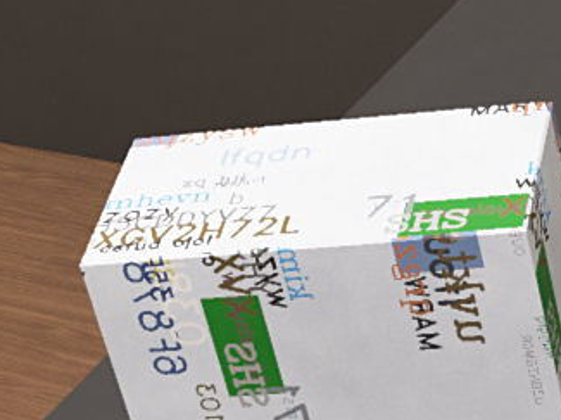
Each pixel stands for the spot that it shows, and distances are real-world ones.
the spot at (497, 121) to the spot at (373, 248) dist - 6 centimetres.
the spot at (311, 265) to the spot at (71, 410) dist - 12.4 centimetres.
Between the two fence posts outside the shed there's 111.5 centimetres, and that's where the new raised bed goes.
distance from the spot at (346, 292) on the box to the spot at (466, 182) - 4.4 centimetres.
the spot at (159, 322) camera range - 71.7 centimetres.
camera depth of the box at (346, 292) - 69.9 centimetres.
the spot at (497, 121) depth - 72.2 centimetres.
